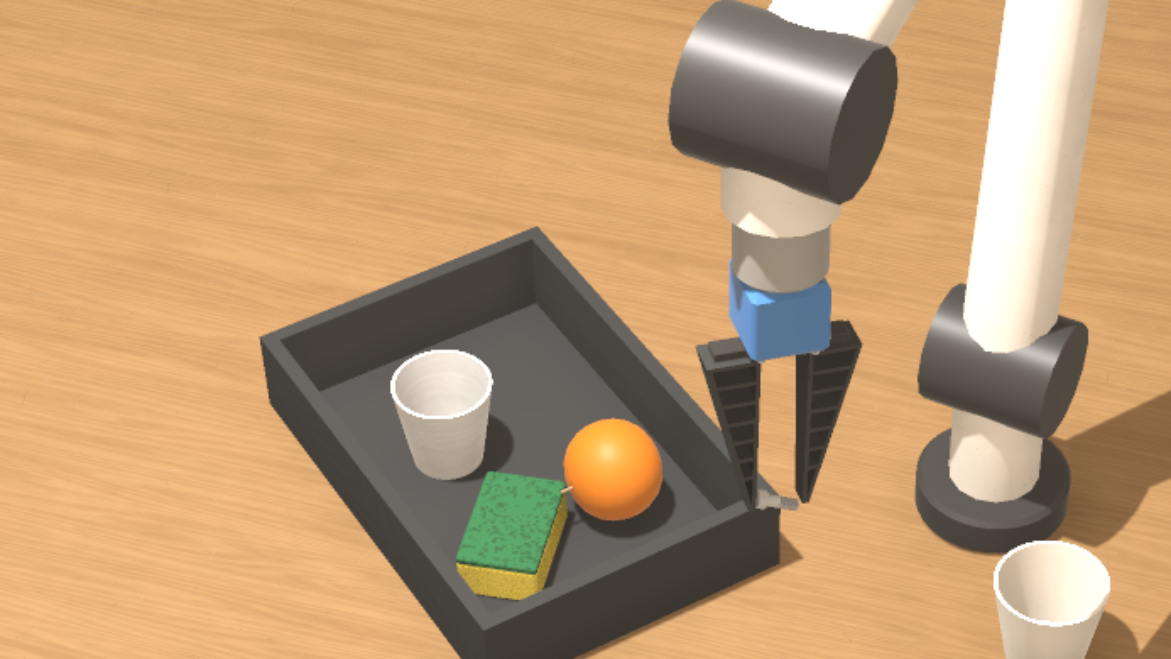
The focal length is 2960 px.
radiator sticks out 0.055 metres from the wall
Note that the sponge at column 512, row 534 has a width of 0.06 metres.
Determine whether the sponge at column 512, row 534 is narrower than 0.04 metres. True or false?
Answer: False.
